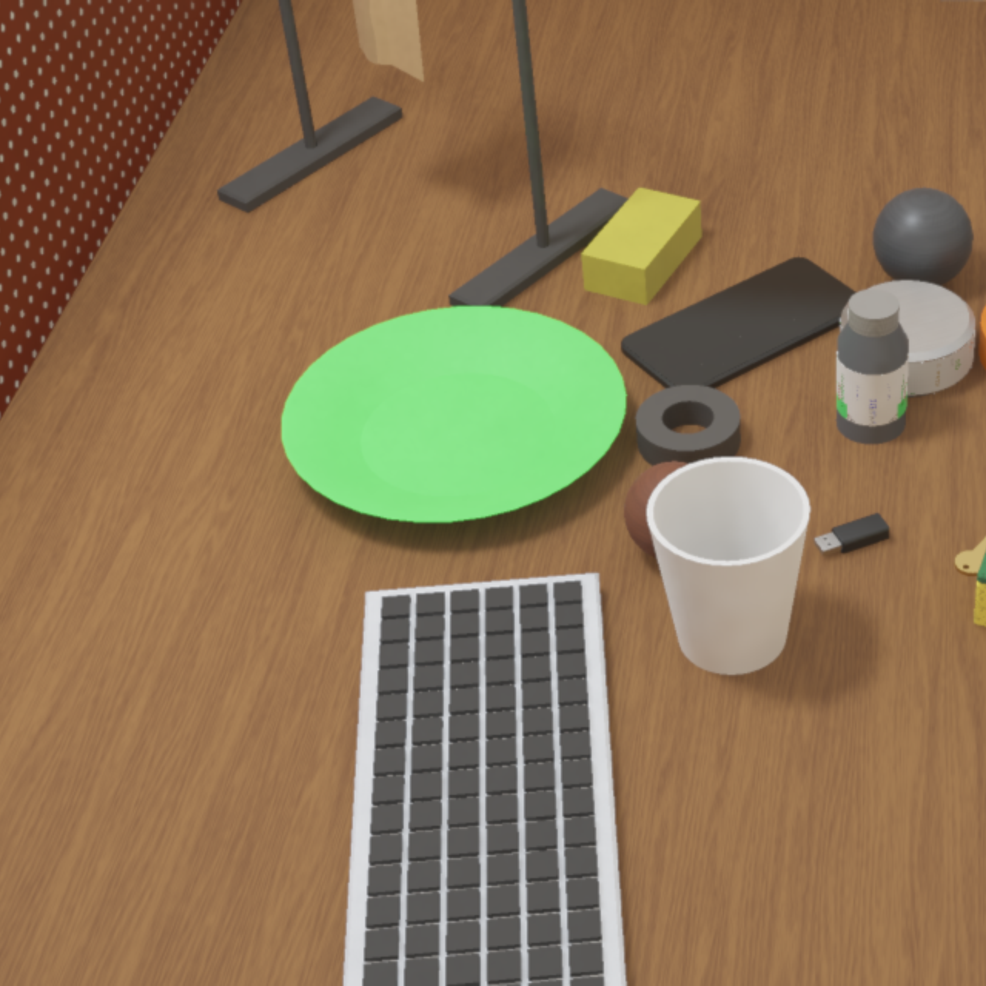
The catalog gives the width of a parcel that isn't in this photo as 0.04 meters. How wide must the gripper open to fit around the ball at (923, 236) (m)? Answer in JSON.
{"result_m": 0.07}
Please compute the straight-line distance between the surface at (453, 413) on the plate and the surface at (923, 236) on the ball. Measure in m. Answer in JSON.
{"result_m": 0.32}
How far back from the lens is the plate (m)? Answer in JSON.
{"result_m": 1.27}
